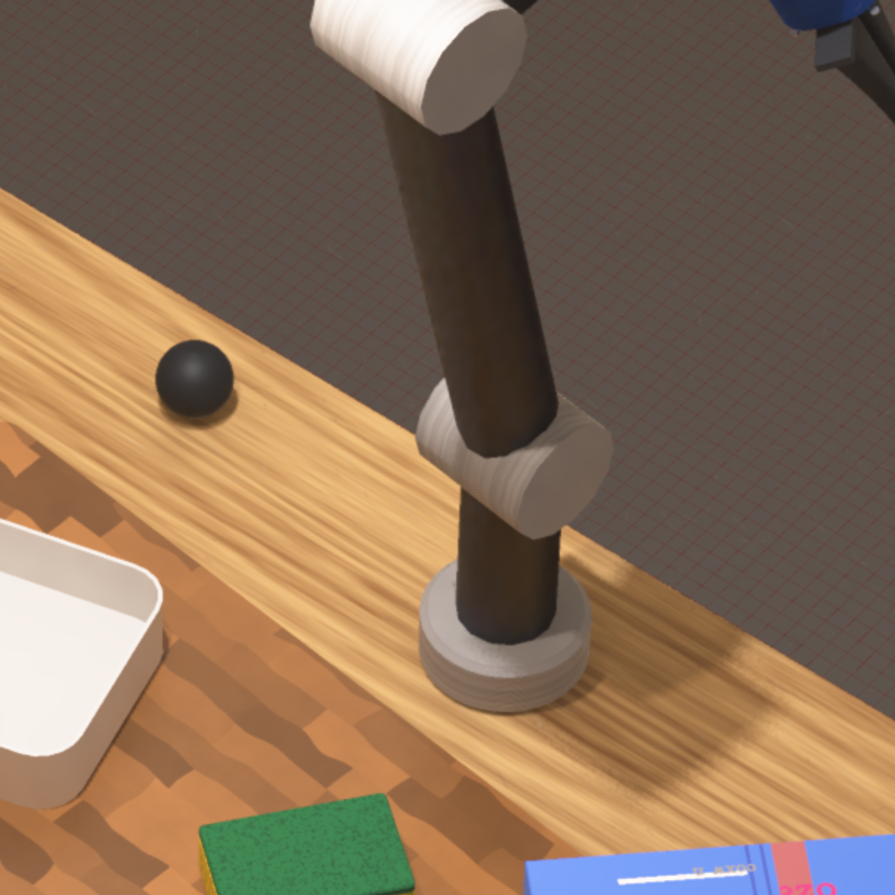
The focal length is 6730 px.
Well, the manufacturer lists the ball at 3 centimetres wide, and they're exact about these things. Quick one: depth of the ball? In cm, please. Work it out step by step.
Physical span = 3.0 cm (your figure)
Endpoints: (155, 379), (232, 379)
Span in the image = 232 - 155 = 77 px
Depth = focal length * physical span / span in the image = 6730 * 3.0 / 77 = 262.2 cm
